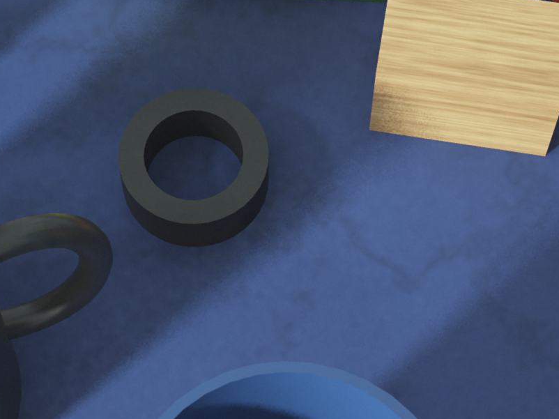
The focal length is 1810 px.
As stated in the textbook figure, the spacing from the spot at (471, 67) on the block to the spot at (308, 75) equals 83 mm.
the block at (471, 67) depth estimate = 709 mm
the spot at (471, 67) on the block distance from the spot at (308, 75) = 83 mm
